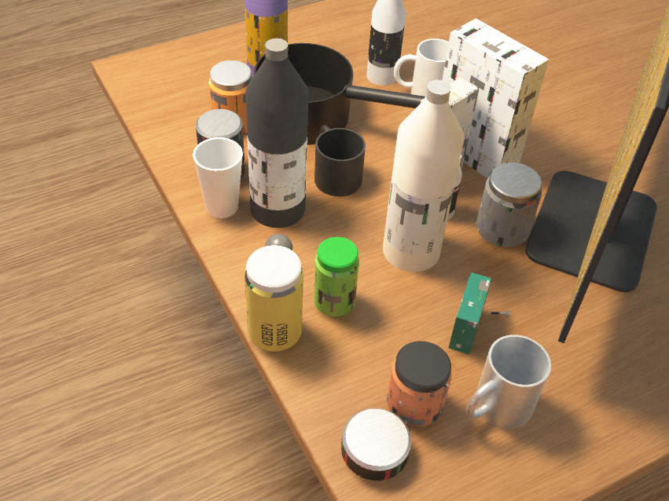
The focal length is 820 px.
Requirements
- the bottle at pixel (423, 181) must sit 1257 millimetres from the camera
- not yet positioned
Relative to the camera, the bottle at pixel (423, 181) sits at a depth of 1101 millimetres.
